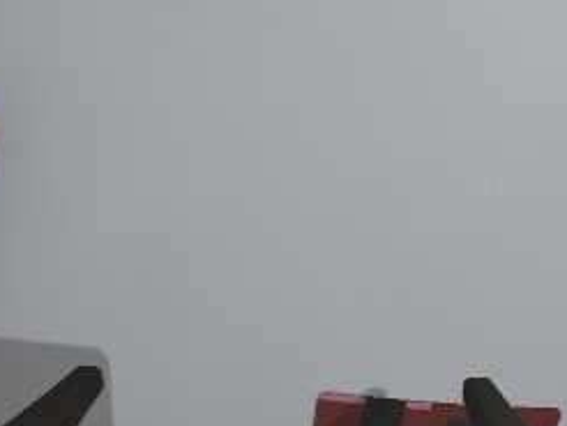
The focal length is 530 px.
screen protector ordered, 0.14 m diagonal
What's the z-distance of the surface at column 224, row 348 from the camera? 0.162 m, roughly.
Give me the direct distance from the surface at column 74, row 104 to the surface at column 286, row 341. The distance is about 0.098 m.
